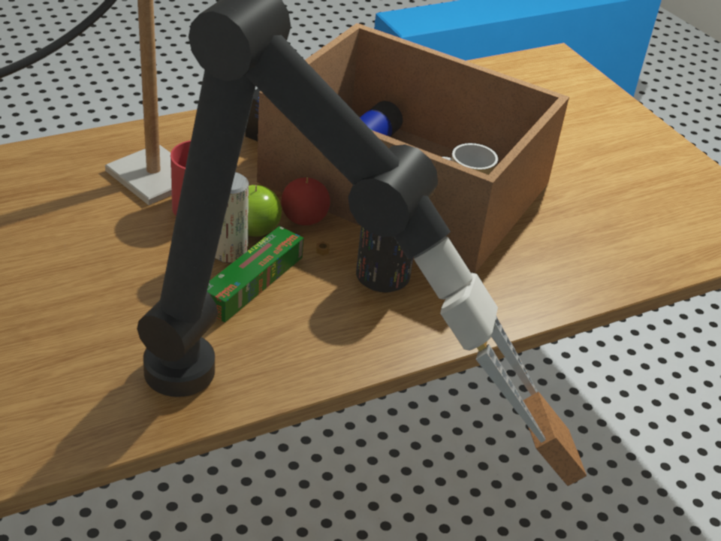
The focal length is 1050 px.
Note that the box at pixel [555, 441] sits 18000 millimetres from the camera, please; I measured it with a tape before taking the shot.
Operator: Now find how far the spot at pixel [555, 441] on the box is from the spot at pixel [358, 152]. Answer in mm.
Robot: That's roughly 361 millimetres.
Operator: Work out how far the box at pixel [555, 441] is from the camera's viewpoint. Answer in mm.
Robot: 18000 millimetres can't be right. It looks like about 1091 millimetres.
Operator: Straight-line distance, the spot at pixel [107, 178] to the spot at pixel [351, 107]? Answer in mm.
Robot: Straight line: 474 millimetres.
